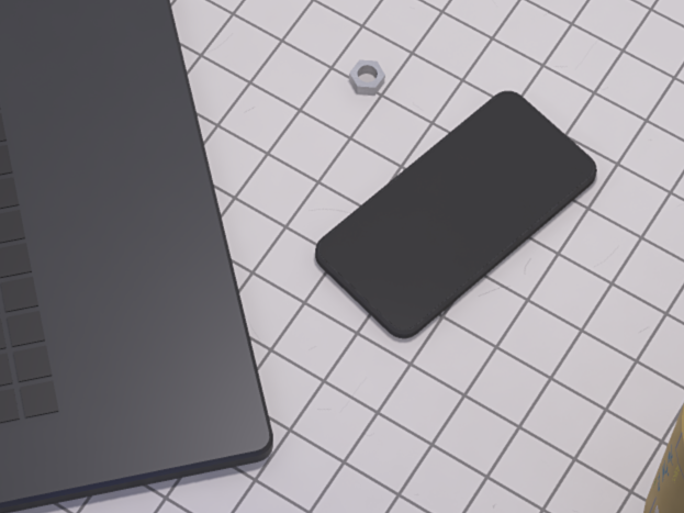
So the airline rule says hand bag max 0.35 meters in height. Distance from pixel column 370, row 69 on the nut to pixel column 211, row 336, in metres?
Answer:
0.176 meters
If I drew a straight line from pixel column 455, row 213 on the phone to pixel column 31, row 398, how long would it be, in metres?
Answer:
0.23 meters
